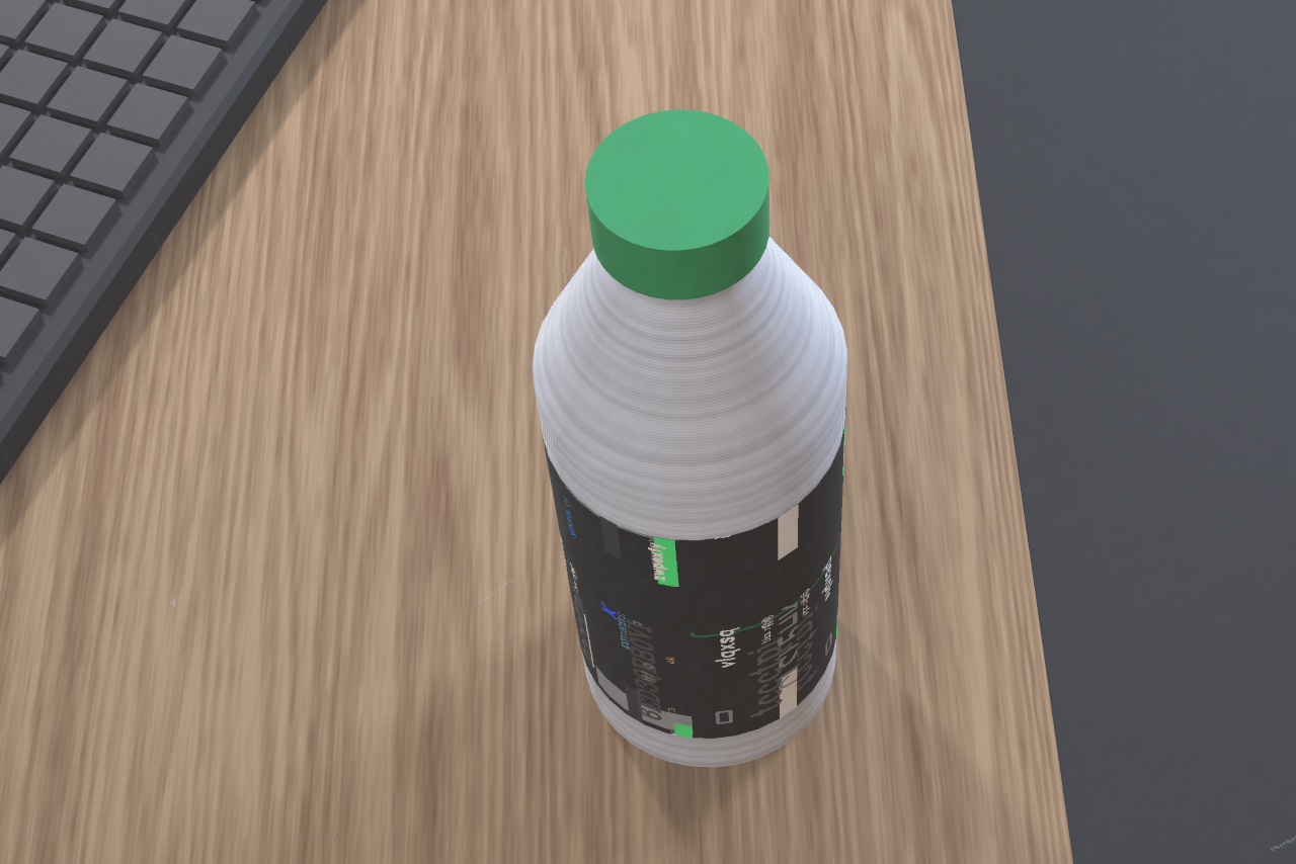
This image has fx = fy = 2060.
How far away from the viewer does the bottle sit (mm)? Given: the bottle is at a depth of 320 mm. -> 320 mm.
